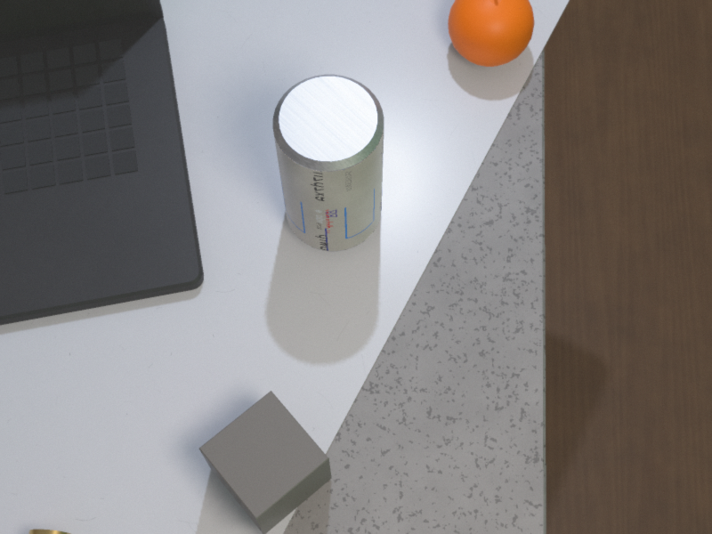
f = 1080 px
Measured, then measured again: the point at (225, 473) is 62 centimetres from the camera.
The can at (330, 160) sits 62.3 centimetres from the camera.
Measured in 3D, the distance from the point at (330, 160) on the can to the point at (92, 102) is 23.2 centimetres.
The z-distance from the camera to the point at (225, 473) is 62 centimetres.
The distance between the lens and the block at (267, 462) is 62.2 centimetres.
